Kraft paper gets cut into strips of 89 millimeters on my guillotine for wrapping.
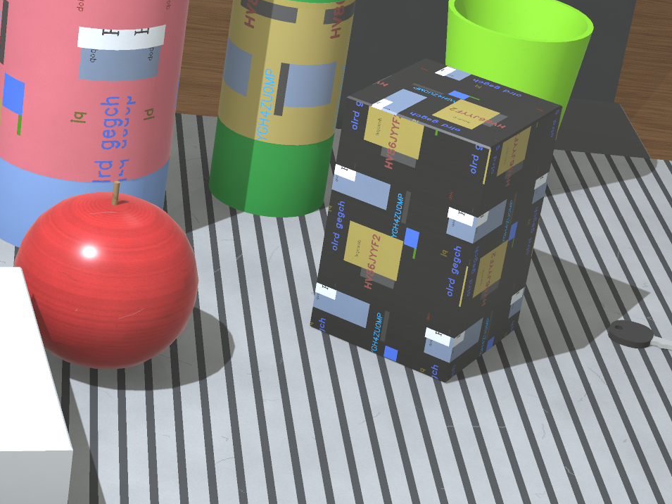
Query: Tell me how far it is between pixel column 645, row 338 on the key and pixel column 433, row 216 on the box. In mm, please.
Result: That's roughly 146 millimeters.
